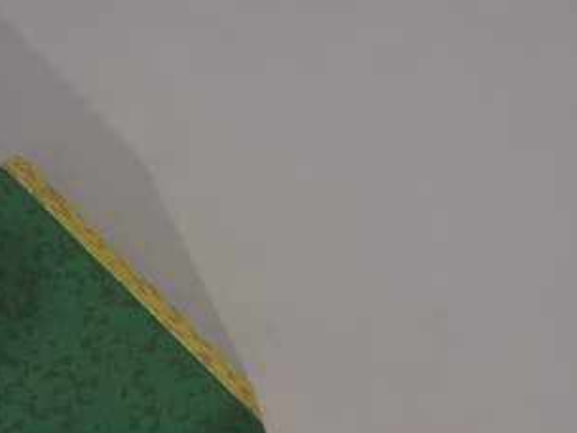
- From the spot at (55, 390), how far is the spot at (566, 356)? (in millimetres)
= 140
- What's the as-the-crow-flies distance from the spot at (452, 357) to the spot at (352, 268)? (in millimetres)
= 38
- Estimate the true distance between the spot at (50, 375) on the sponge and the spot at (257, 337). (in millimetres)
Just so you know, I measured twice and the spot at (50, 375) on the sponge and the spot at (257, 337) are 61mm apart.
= 61
